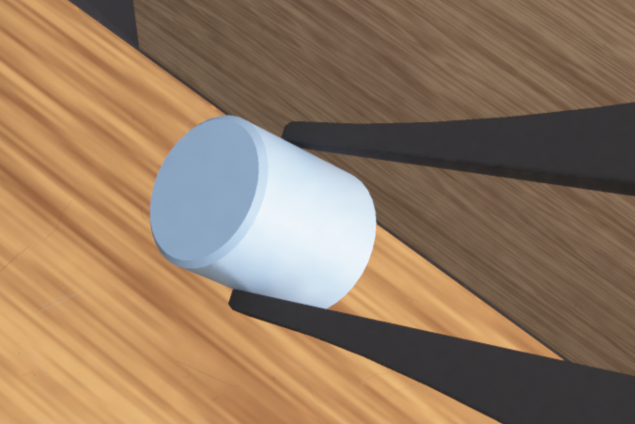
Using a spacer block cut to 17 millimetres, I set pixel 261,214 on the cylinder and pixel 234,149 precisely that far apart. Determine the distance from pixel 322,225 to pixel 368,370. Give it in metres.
0.259 metres
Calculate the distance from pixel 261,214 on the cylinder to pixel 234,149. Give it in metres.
0.017 metres
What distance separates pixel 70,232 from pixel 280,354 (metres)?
It comes to 0.092 metres.
